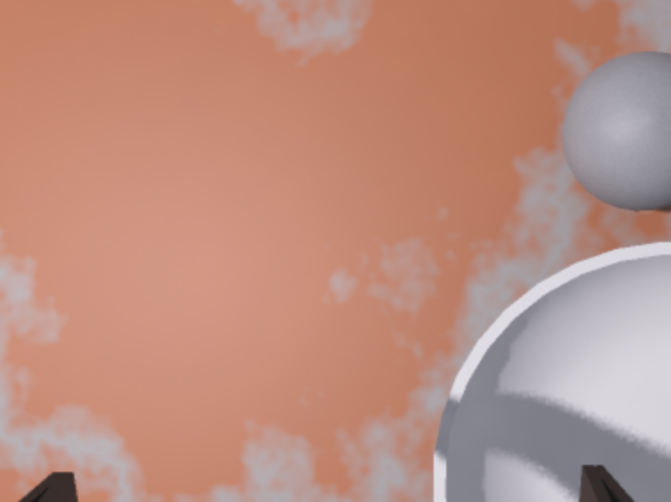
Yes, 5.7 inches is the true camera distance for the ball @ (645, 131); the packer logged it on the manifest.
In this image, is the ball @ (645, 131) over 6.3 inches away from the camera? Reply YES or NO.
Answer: NO
